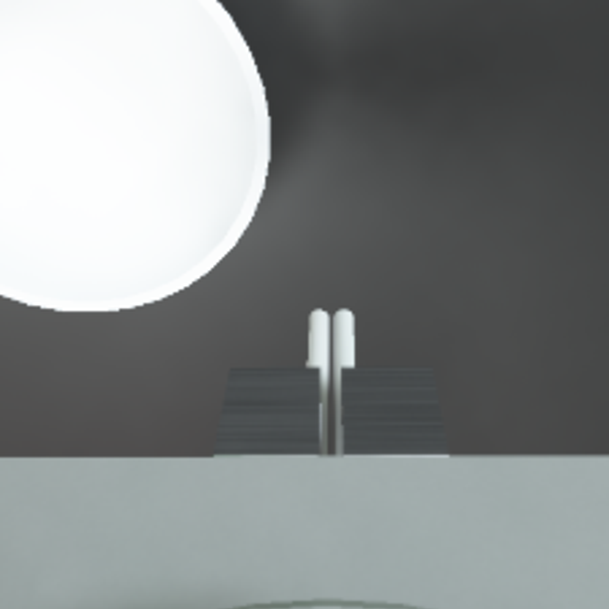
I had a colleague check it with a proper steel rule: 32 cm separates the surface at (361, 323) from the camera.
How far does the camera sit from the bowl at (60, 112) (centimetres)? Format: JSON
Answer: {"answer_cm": 27.3}
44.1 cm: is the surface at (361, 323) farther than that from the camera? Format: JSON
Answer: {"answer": false}
